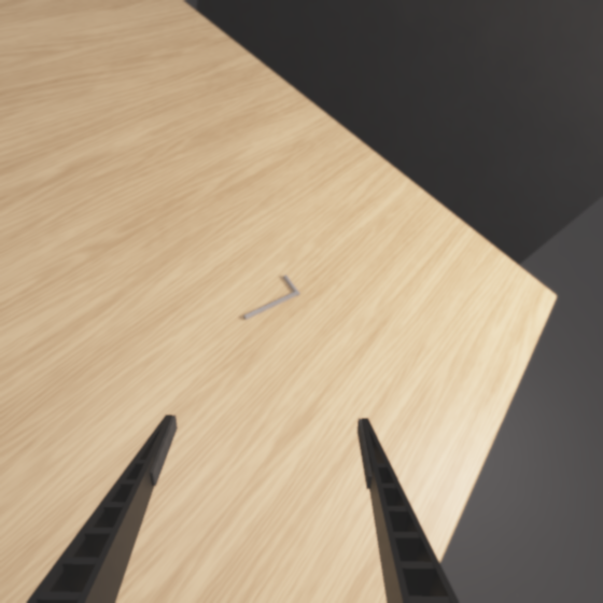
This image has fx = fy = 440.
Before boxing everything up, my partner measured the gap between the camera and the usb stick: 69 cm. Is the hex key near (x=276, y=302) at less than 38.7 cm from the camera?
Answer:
Yep
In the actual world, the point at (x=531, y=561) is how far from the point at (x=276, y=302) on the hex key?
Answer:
Approx. 111.5 cm
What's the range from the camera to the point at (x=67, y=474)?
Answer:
Approx. 22.3 cm
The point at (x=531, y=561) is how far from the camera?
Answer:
Approx. 104.6 cm
